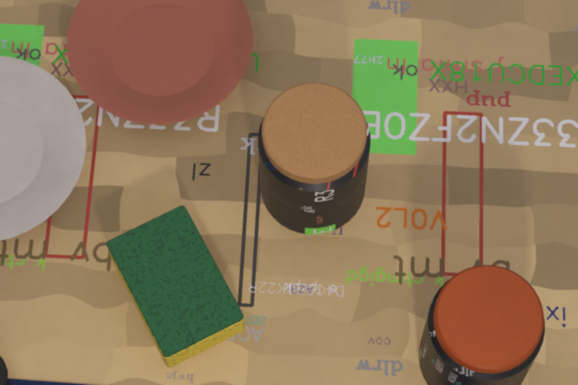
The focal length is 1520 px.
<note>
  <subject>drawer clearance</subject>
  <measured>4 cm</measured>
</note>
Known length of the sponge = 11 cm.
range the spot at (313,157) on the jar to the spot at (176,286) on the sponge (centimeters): 15
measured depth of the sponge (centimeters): 117
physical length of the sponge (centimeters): 11
